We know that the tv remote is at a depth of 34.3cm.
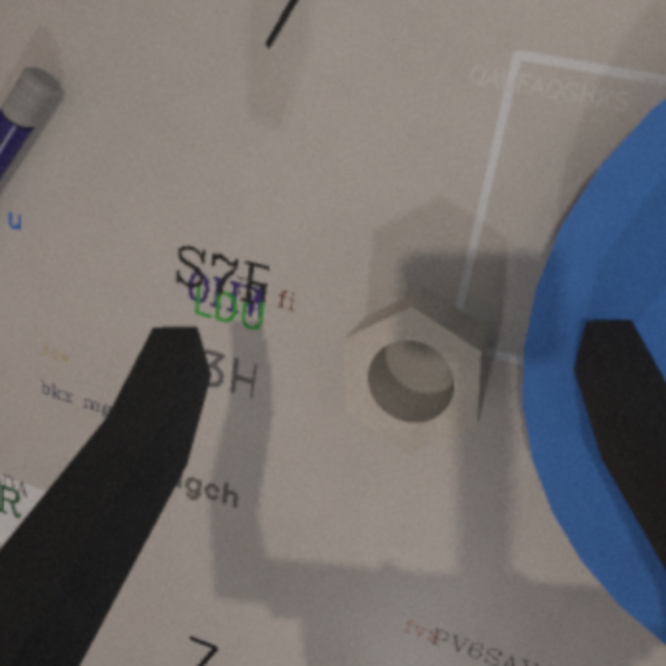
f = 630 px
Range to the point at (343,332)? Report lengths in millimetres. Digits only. 169
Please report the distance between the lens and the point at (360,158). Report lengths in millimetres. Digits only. 152
